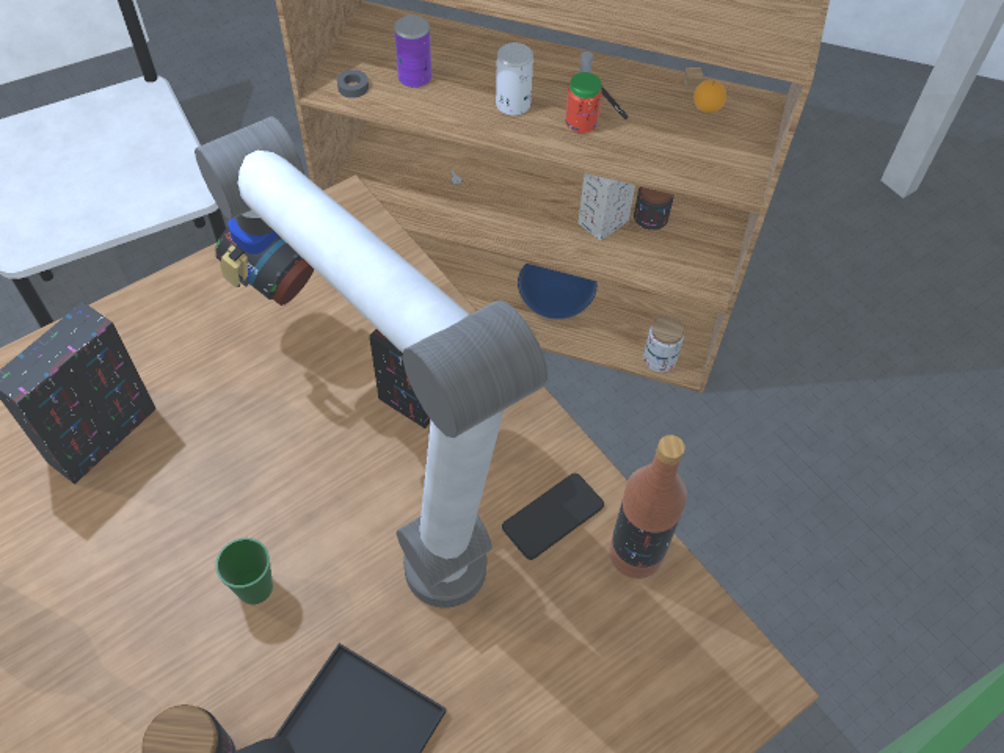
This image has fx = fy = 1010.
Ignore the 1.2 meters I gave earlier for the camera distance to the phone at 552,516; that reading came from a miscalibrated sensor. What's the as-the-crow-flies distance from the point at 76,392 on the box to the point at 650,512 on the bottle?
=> 0.77 meters
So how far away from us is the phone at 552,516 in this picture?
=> 1.43 meters
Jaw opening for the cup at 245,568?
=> 0.08 meters
